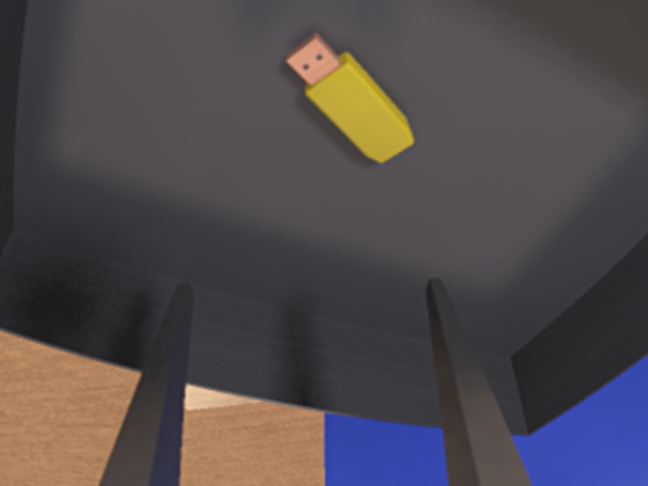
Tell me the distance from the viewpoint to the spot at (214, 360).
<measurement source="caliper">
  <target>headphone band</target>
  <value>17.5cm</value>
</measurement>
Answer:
It's about 22.5cm away.
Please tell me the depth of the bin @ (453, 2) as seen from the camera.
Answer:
About 14.9cm.
